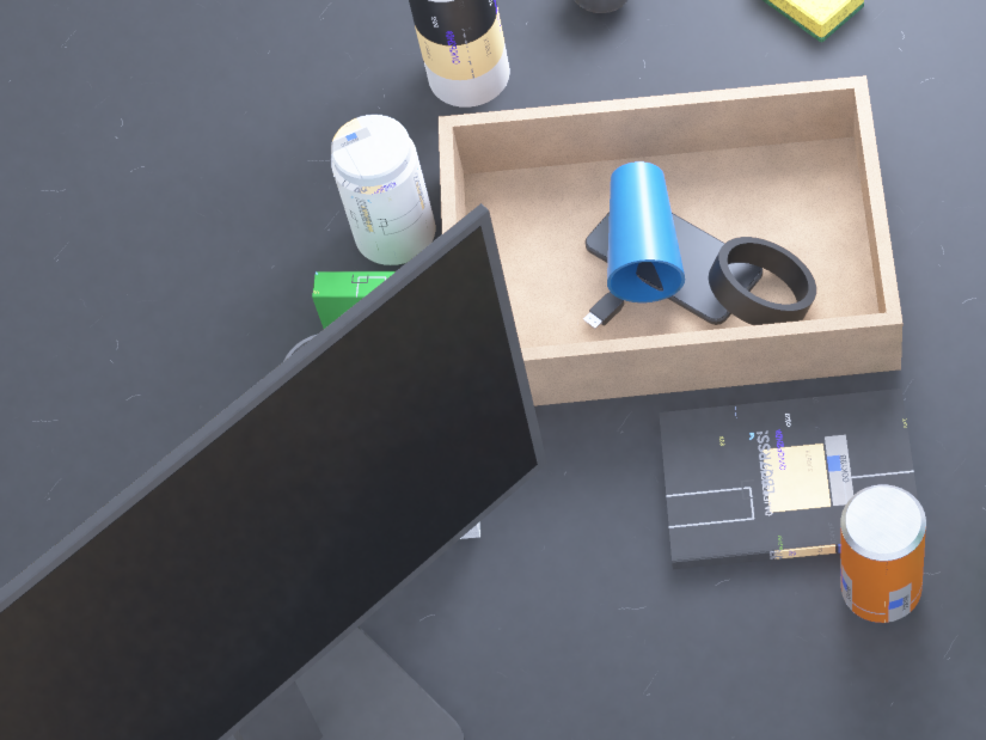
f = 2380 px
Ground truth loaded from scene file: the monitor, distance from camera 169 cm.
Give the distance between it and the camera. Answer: 169 cm.
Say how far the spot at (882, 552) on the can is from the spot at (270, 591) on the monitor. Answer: About 48 cm.
